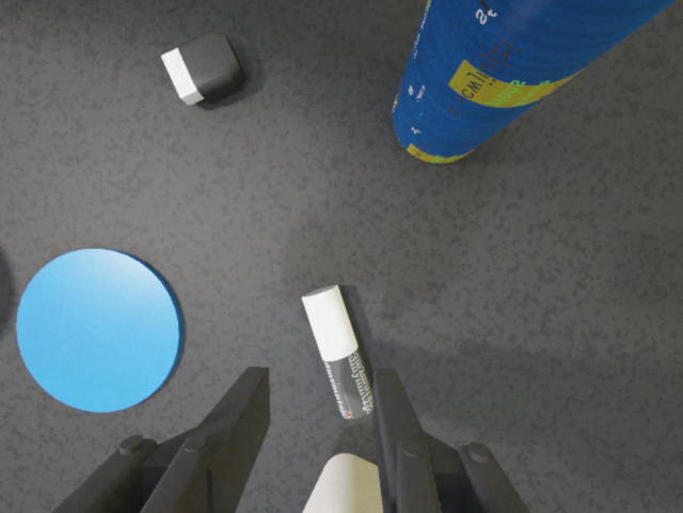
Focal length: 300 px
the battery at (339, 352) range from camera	159 mm
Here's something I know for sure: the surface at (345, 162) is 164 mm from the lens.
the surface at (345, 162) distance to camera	164 mm
